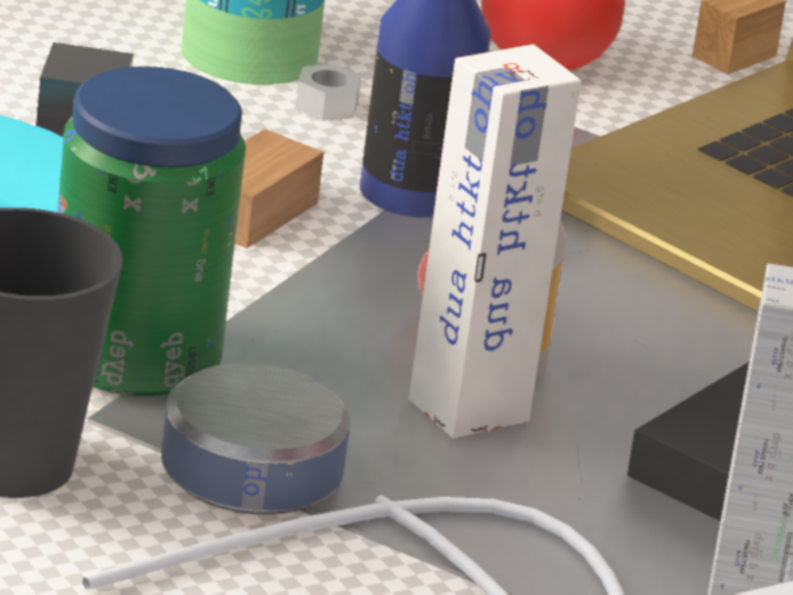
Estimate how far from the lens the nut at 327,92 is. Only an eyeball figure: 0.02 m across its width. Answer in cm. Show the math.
Real size ≈ 3.3 cm
Opposite edges: (297, 88), (358, 96)
Size in pixels = √((358 − 297)² + (96 − 88)²) = 62 px
Focal length ≈ 4400 px
Depth = focal length × real size / size in pixels = 4400 × 3.3 / 62 = 234.2 cm
